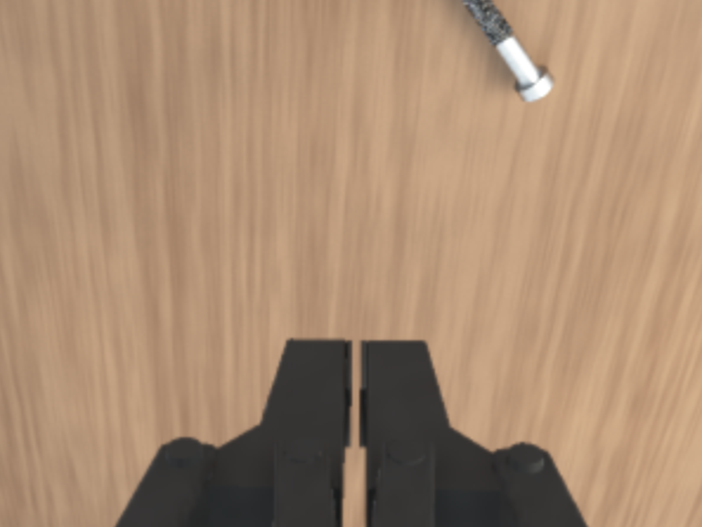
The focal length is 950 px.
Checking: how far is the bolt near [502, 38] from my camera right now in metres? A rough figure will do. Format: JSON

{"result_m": 0.22}

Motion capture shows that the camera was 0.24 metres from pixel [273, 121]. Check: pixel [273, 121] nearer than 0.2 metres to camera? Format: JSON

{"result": false}

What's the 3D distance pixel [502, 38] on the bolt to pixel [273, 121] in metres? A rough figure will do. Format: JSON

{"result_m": 0.06}

